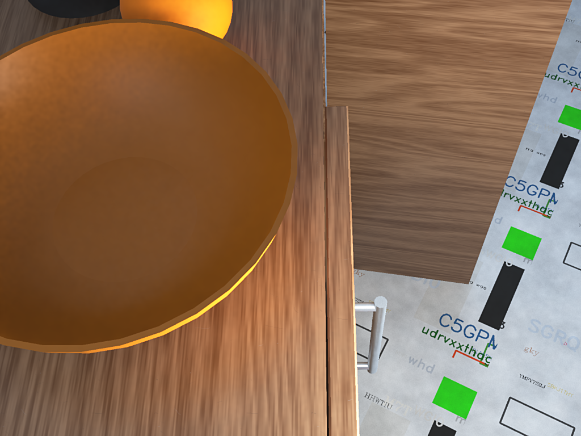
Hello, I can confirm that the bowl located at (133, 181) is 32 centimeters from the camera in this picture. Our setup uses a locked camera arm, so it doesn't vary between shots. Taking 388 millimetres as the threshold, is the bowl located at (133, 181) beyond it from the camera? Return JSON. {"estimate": false}
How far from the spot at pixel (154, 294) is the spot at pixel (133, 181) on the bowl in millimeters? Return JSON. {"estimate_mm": 59}
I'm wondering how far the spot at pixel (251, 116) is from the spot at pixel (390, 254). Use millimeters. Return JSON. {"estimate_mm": 505}
